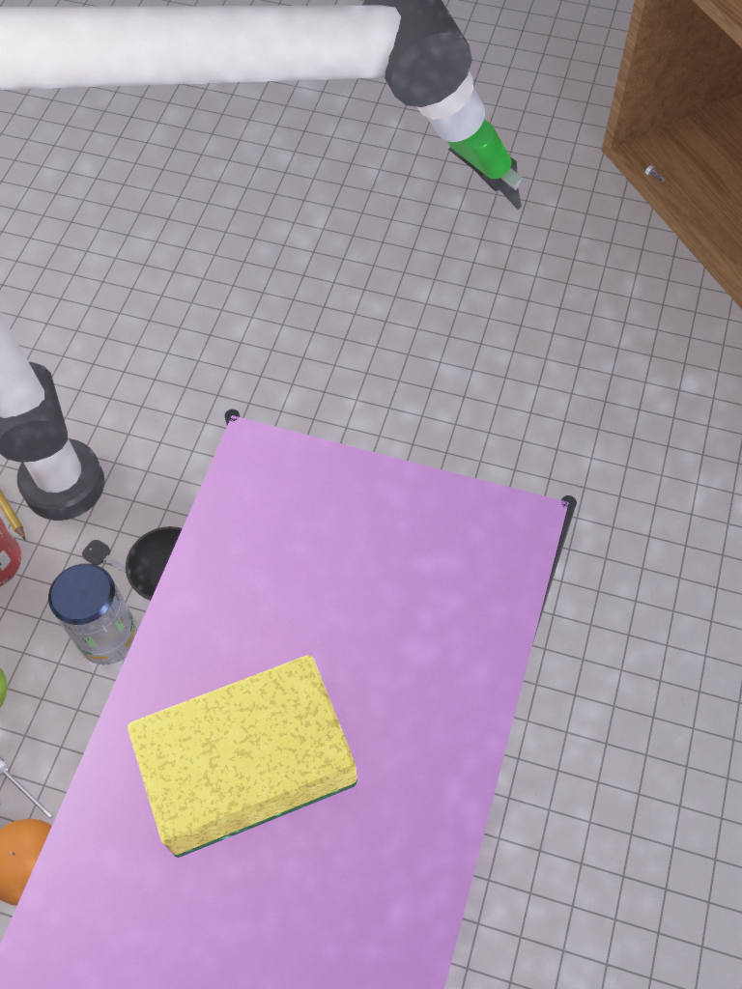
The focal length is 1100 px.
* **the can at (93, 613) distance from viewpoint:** 1077 millimeters
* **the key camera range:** 1241 millimeters
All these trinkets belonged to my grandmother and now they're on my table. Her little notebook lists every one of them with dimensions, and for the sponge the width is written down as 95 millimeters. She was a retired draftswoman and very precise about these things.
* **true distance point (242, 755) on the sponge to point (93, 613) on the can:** 596 millimeters
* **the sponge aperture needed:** 95 millimeters
